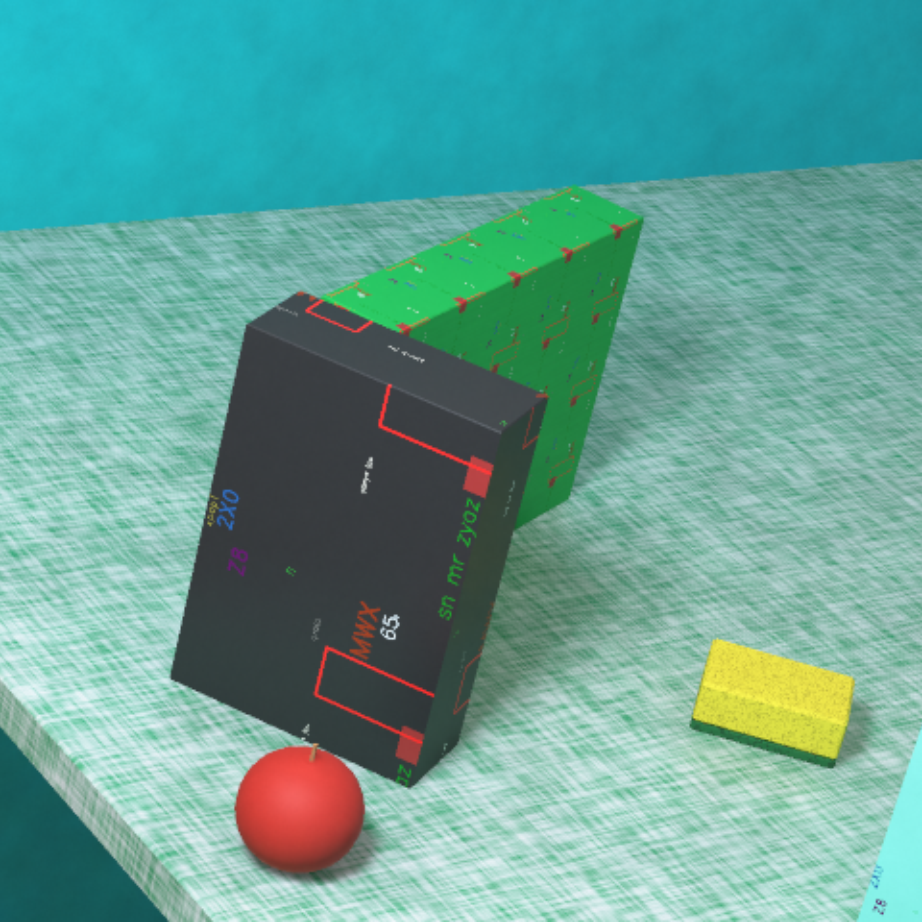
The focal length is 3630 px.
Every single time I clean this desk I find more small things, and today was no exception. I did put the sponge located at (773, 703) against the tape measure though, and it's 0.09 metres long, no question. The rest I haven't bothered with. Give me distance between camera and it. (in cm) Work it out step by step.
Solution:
Real size: about 9.0 cm (as stated)
Edges: (700, 682), (846, 724)
Size in the image = sqrt((846 - 700)^2 + (724 - 682)^2) = 152 px
Depth = focal length * real size / size in the image = 3630 * 9.0 / 152 = 214.9 cm
